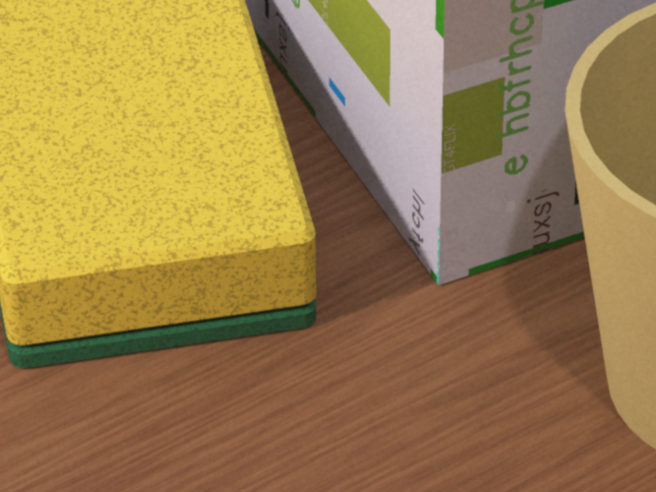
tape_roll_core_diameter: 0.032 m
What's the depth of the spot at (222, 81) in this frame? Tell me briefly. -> Estimated at 0.745 m.
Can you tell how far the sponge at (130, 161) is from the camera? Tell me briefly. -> Approximately 0.724 m.
